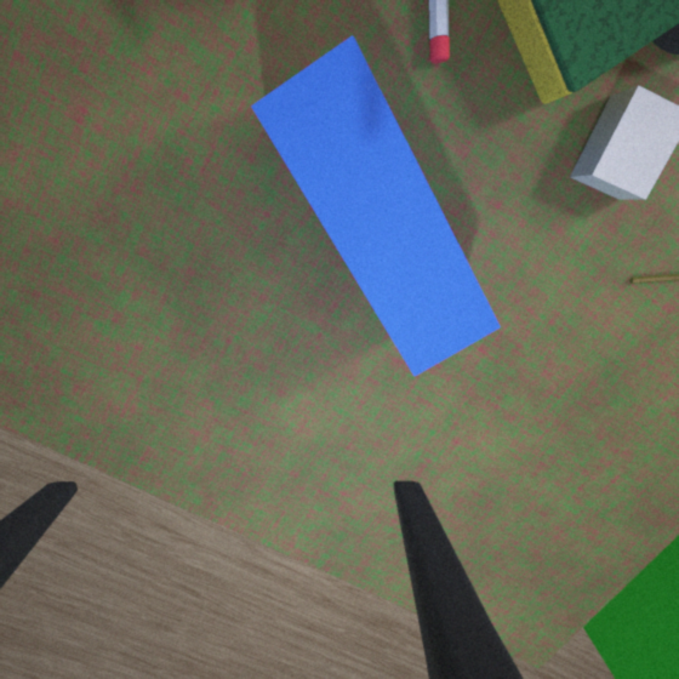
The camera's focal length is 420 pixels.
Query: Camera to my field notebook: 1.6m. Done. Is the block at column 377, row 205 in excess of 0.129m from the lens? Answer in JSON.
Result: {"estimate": true}
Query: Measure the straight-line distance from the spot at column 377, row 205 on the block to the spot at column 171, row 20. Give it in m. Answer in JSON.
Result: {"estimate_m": 0.158}
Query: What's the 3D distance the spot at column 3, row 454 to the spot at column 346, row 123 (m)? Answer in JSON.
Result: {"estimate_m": 1.587}
